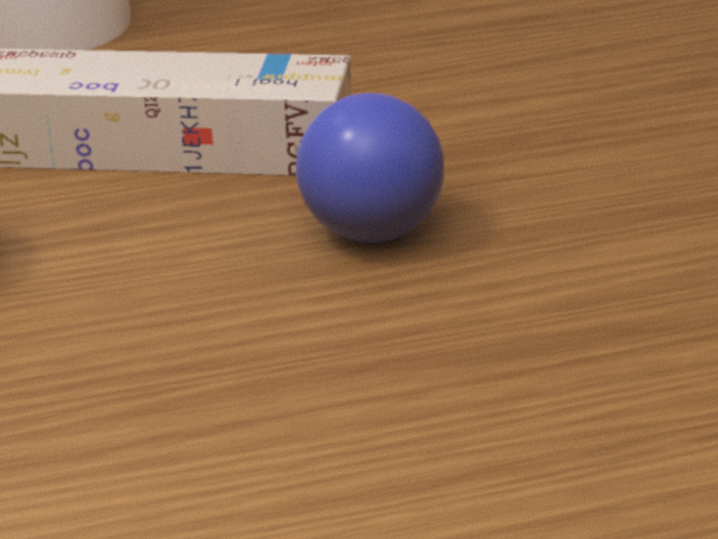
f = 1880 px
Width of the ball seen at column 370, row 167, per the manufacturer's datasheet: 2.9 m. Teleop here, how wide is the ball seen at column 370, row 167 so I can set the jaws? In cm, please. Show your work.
2.9 m can't be right, so I'll go by the picture.
Distance from the camera ≈ 75.1 cm
Edges: (296, 168), (443, 168)
Size in the image = 443 − 296 = 147 px
Physical size = distance from the camera × size in the image / focal length = 75.1 × 147 / 1880 = 5.9 cm
